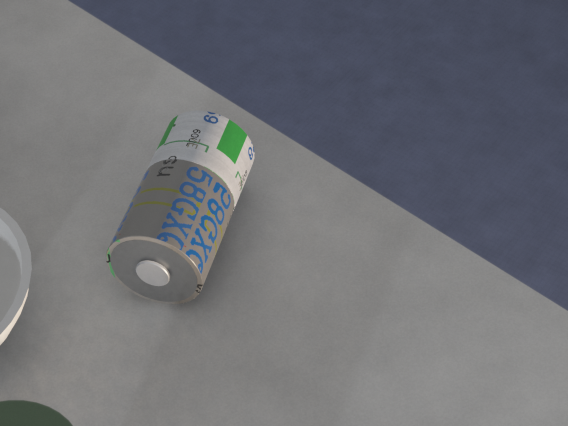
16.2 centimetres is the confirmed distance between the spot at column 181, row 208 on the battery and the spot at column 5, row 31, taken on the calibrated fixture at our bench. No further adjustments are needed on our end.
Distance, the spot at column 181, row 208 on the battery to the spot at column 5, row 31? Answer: 16.2 centimetres
